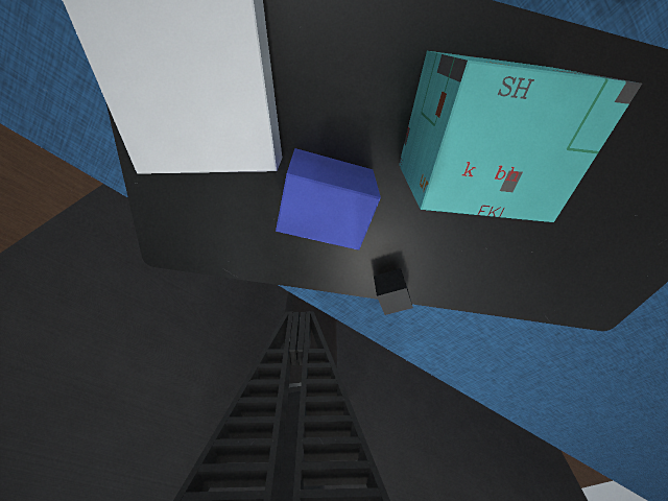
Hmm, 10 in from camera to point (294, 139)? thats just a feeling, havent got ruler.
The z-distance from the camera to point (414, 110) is 8 in.
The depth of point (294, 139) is 8 in.
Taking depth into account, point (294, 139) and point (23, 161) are 55 in apart.
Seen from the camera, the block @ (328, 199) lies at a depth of 7 in.
